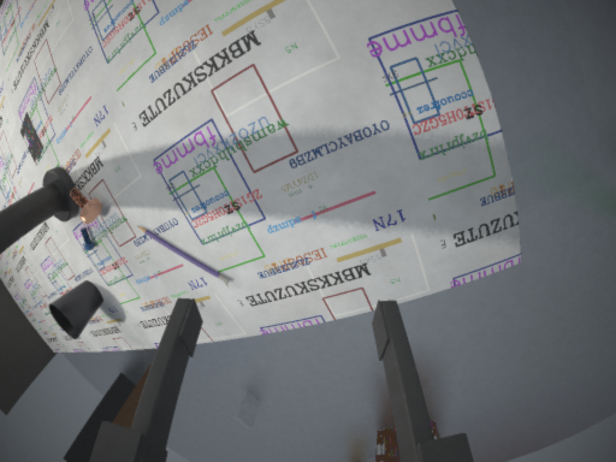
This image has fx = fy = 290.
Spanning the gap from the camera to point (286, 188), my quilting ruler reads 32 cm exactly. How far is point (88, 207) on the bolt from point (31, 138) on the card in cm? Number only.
25
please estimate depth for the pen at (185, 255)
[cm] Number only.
38.7
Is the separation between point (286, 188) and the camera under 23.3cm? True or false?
False
